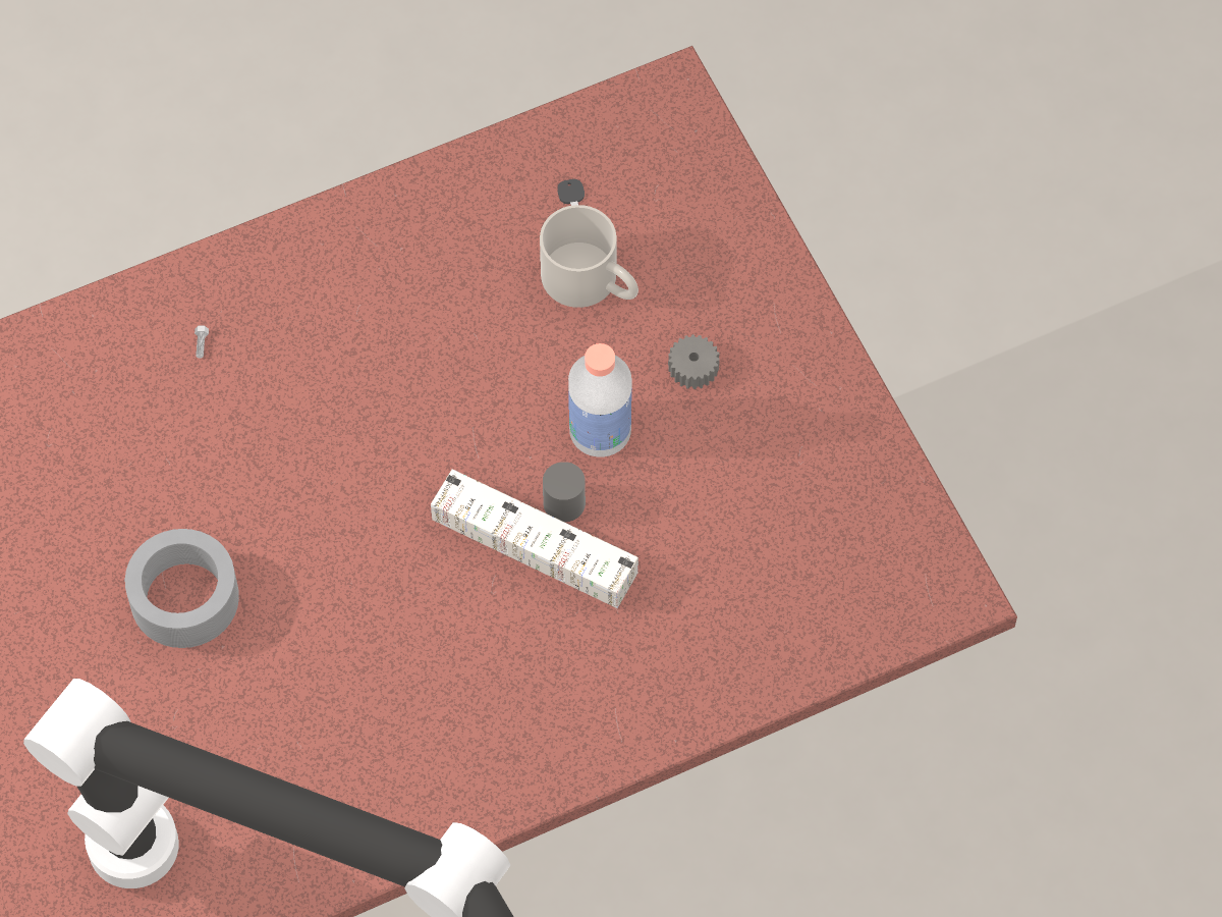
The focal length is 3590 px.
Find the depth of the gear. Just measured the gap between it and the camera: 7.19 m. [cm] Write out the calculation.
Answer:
Depth ≈ 719.0 cm, as given
There's nothing to calculate: the depth is 719.0 cm.
